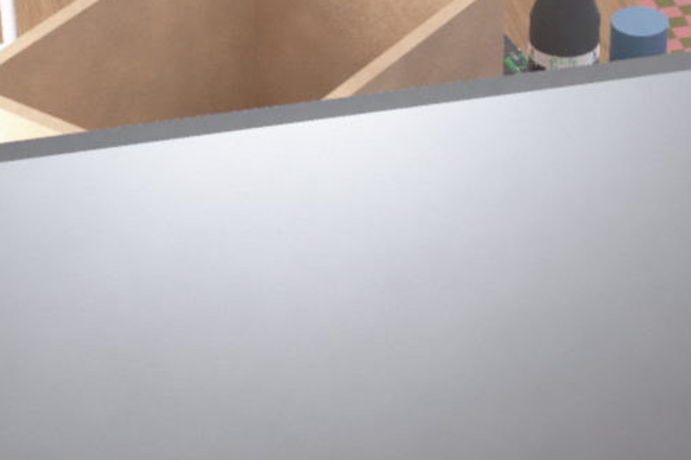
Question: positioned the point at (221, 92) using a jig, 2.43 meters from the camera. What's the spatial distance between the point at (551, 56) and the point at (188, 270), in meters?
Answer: The Euclidean distance from the point at (551, 56) to the point at (188, 270) measures 0.81 meters.

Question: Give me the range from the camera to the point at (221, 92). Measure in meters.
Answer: The point at (221, 92) sits 2.43 meters from the camera.

